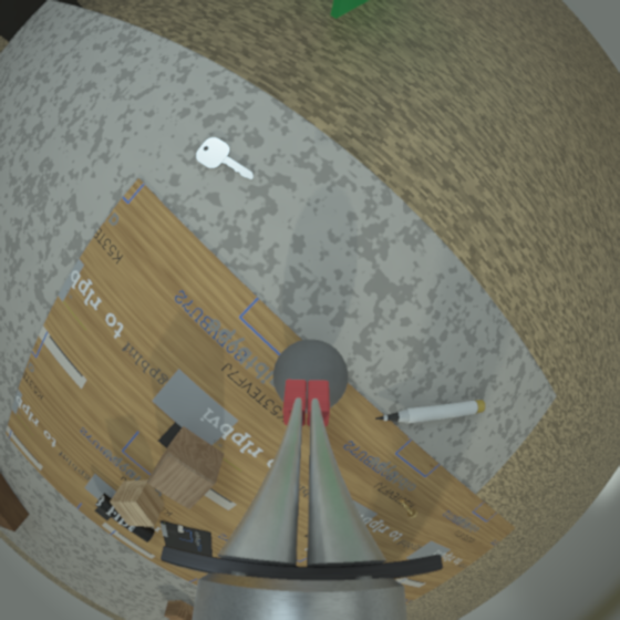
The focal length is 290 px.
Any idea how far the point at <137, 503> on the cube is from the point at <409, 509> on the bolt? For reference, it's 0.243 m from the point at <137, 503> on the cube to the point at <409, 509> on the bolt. 0.243 m
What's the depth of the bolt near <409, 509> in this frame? 0.221 m
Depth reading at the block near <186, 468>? 0.16 m
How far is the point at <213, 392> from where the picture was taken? 0.193 m
